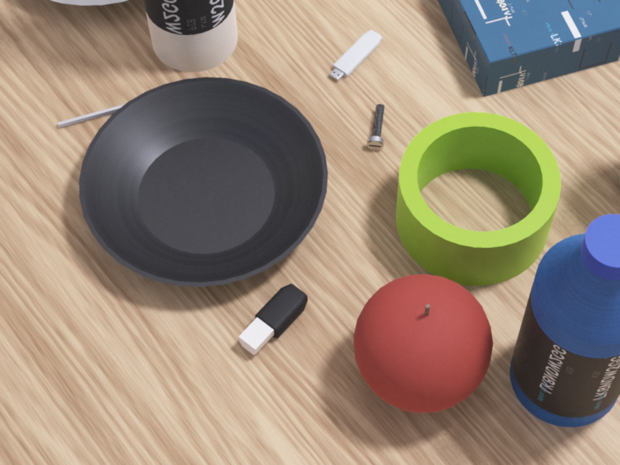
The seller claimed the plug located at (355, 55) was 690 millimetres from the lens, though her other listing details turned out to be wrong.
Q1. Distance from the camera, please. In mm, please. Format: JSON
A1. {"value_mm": 879}

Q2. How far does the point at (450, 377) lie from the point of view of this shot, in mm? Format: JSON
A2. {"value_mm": 701}

